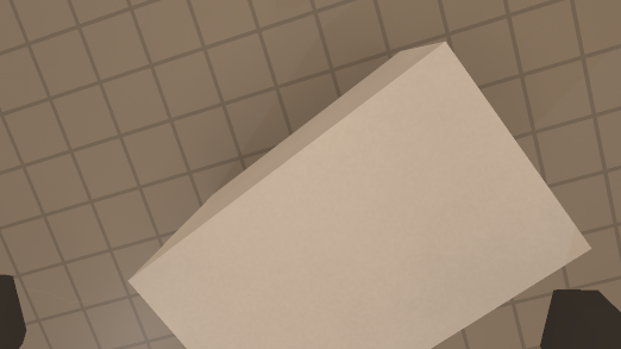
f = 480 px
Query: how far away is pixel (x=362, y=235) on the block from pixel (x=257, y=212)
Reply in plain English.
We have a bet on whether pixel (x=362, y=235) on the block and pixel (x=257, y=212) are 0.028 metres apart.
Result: Around 0.021 metres.
